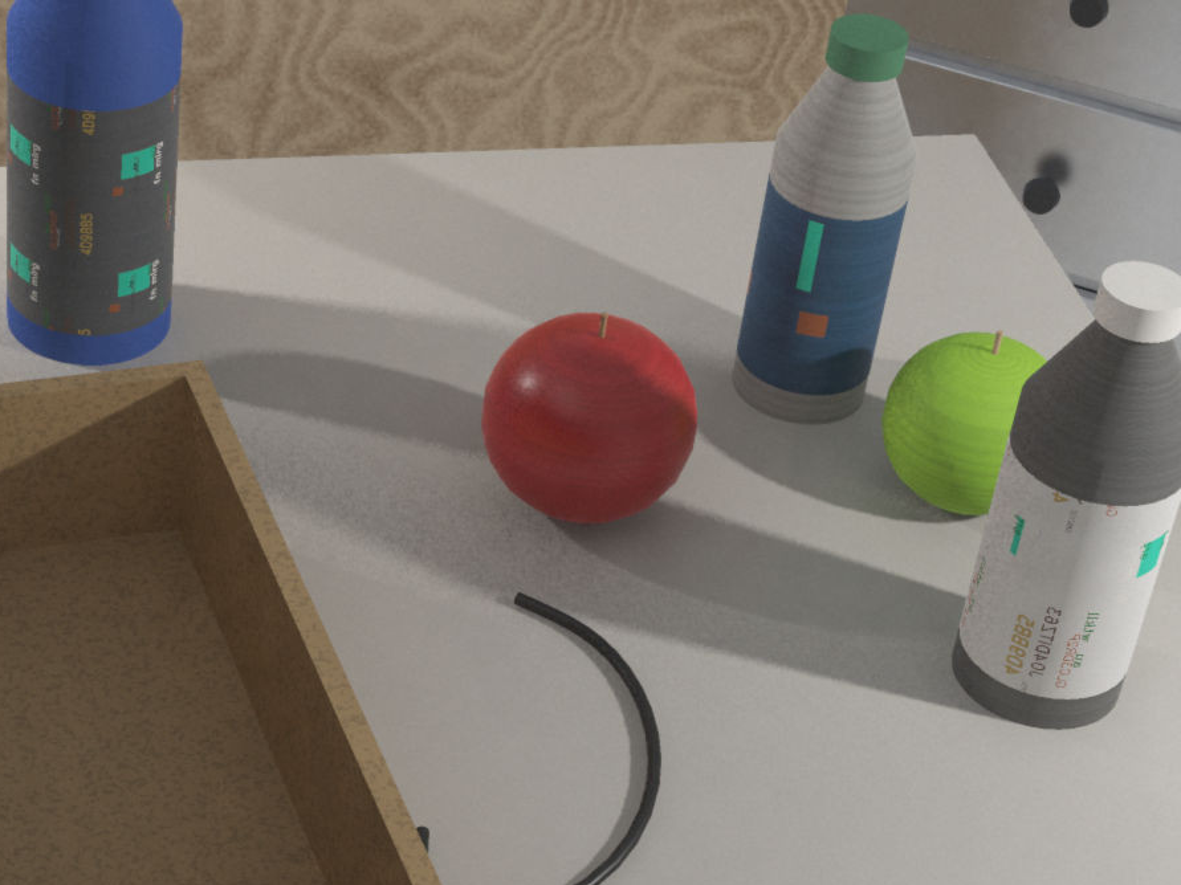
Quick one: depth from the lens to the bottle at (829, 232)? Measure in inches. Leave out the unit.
46.2
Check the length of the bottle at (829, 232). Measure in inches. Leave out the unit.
6.8
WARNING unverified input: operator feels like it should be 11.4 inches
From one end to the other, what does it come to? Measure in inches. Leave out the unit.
6.8
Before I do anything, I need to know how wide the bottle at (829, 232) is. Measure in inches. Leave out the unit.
2.2
